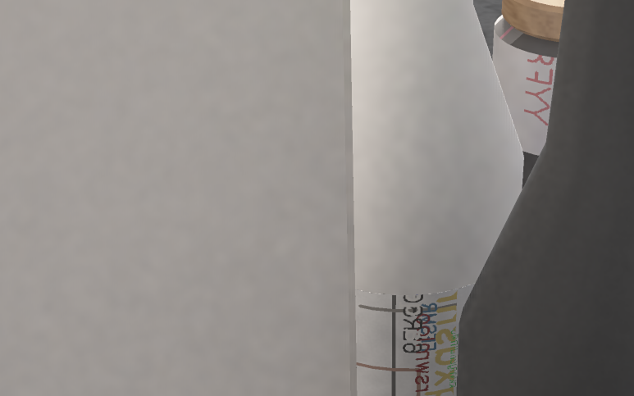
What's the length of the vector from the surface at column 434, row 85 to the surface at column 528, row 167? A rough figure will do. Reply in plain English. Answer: About 25 centimetres.
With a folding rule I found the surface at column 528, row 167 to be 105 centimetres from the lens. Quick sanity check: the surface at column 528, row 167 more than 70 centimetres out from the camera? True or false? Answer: True
